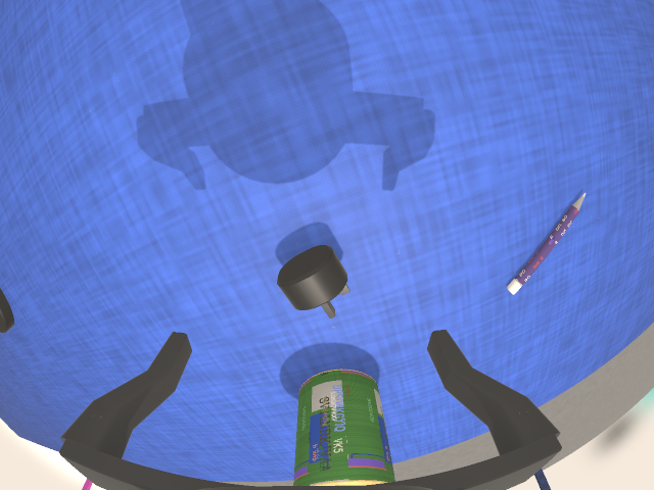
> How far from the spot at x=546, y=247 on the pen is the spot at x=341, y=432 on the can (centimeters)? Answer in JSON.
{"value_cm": 21}
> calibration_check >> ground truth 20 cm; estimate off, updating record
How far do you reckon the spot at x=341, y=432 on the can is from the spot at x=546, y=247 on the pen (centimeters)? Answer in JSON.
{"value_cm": 20}
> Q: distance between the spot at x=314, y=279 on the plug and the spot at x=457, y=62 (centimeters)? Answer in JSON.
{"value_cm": 15}
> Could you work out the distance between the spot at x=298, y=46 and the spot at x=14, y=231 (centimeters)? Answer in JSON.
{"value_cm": 31}
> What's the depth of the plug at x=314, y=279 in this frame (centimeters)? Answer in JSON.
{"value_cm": 15}
